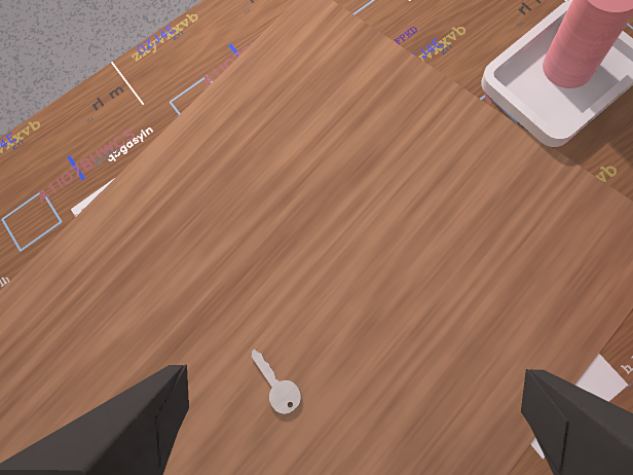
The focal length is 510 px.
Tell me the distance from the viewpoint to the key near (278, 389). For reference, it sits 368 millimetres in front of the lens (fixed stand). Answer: 368 millimetres.
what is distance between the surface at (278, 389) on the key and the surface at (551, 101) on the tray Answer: About 308 millimetres.
